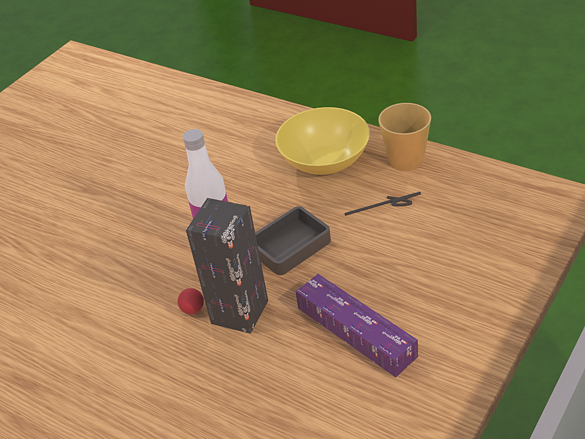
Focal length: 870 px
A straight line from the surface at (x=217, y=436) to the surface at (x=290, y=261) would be 0.32m long.
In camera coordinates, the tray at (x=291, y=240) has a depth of 1.42m.
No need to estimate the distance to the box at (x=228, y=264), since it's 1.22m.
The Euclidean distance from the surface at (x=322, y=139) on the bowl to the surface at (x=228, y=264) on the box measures 0.48m.
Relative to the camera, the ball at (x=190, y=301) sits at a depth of 1.33m.
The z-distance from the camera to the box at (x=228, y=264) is 1.22m.
